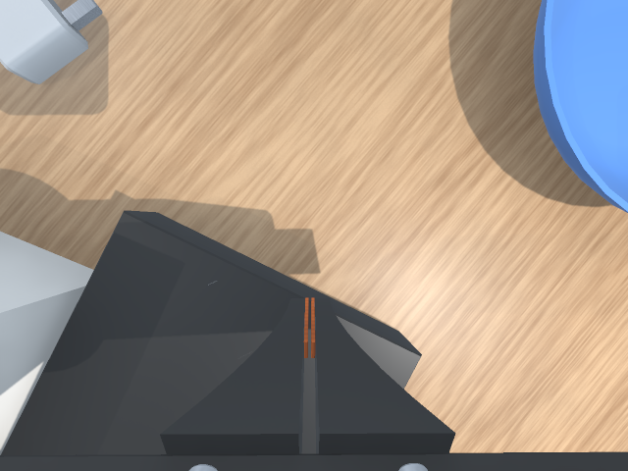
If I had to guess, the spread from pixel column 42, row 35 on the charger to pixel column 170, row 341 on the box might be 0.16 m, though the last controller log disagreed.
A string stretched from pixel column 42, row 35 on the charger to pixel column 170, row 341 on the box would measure 0.143 m.
